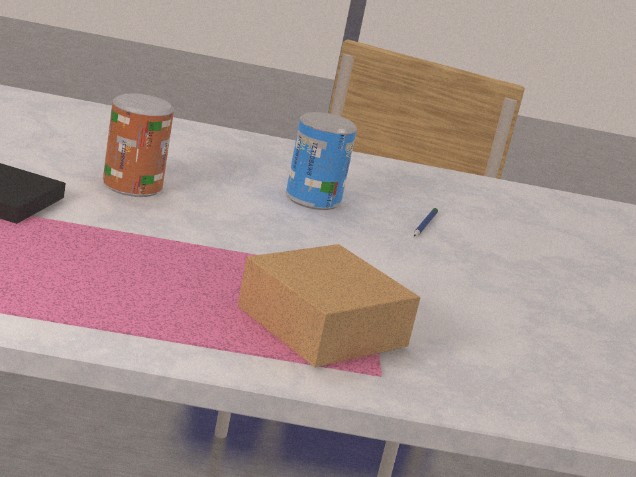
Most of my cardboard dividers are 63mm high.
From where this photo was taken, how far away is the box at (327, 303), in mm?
Approximately 1013mm
